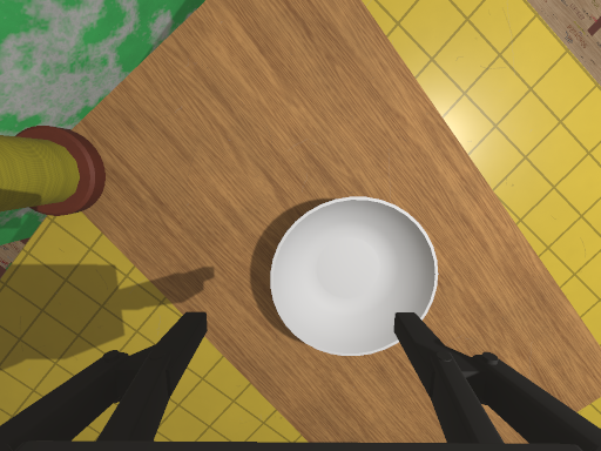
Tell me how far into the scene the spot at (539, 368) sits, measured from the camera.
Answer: The spot at (539, 368) has a depth from the camera of 37.6 cm.
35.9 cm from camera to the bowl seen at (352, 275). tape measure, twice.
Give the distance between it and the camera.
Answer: The bowl seen at (352, 275) has a depth from the camera of 35.9 cm.
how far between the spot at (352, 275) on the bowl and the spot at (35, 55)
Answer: Going straight from the spot at (352, 275) on the bowl to the spot at (35, 55) covers 57.4 cm.
